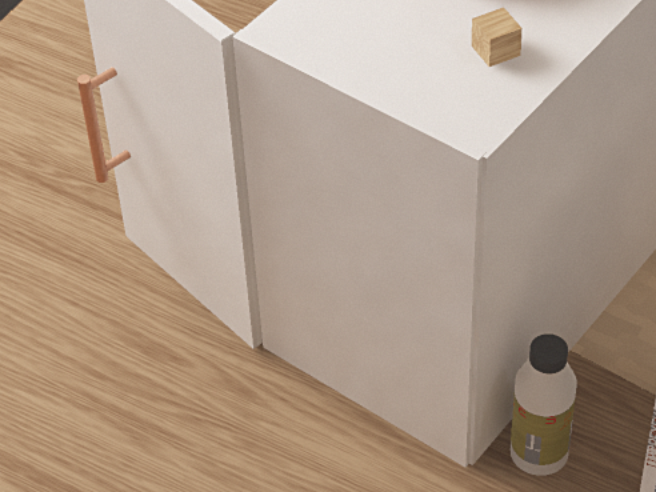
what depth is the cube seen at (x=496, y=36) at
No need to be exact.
about 1.2 meters
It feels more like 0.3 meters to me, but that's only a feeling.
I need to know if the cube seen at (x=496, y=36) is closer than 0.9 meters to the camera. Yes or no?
no
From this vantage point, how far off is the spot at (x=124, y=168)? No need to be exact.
about 1.6 meters
